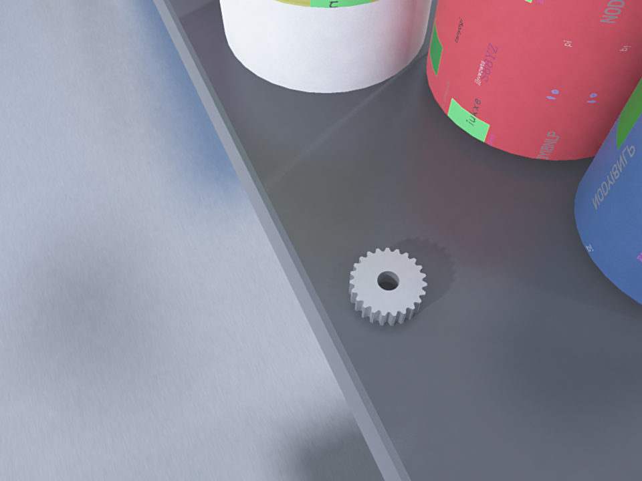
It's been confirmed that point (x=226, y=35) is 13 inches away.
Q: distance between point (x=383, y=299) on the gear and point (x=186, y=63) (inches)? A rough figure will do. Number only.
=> 8
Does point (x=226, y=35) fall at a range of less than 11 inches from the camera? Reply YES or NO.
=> NO.
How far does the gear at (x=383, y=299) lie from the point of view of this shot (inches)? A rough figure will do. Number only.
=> 9
